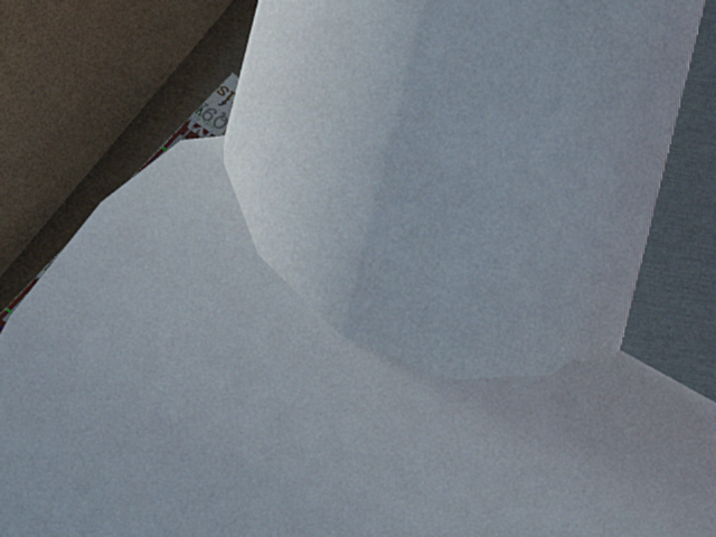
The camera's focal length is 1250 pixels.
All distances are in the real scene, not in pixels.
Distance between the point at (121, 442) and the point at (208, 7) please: A string stretched from the point at (121, 442) to the point at (208, 7) would measure 48 centimetres.
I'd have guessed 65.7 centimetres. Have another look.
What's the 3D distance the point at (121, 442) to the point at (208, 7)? From the point at (121, 442) to the point at (208, 7) it is 48 centimetres.
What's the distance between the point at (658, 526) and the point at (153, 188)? The straight-line distance between the point at (658, 526) and the point at (153, 188) is 7.2 centimetres.
